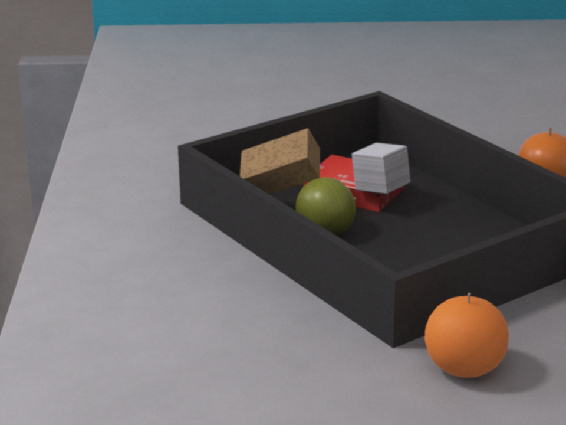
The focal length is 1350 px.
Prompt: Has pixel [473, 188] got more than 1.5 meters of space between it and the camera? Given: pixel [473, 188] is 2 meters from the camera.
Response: Yes.

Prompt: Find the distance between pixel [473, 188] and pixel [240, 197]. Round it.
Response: 0.4 meters.

